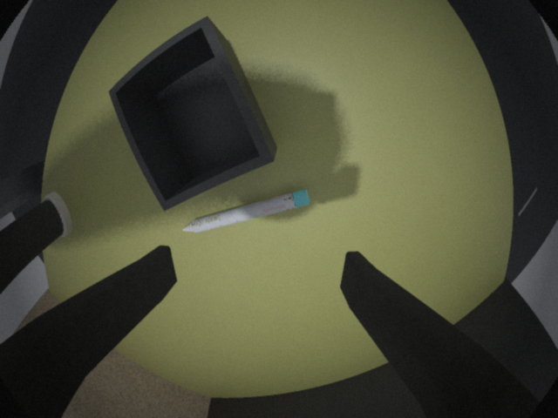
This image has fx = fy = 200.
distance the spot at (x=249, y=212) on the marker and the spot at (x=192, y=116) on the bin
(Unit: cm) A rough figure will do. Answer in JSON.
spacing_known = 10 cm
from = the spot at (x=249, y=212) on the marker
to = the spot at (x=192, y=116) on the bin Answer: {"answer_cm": 10}
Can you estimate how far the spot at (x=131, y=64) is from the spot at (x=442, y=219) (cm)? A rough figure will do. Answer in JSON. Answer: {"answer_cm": 39}
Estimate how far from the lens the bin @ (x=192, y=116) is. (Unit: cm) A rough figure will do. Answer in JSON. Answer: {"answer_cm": 15}
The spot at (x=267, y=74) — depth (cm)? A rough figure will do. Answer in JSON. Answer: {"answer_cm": 14}
